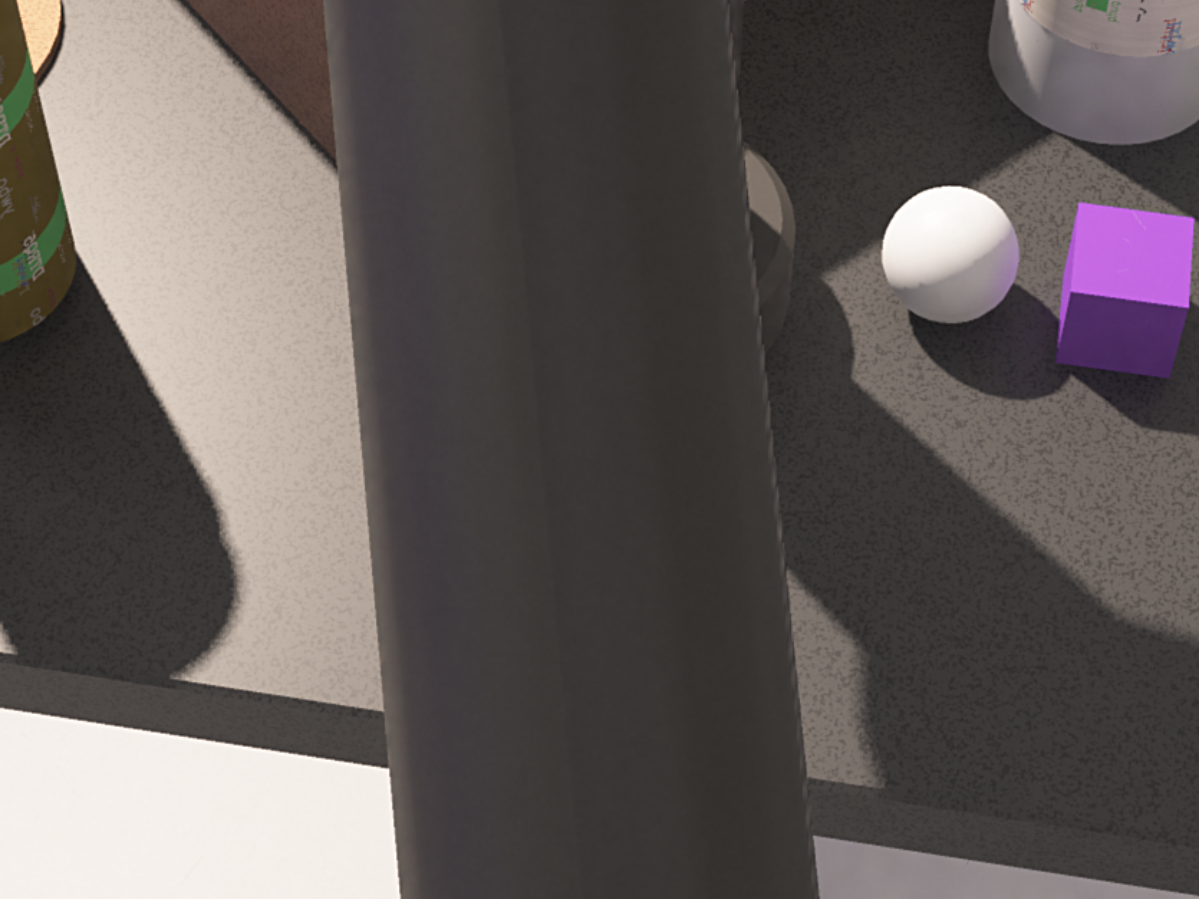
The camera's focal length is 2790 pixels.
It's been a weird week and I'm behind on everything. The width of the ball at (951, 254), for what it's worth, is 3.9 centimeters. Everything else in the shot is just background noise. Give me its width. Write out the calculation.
True size ≈ 3.9 cm (from the question)
So the width is 3.9 cm.
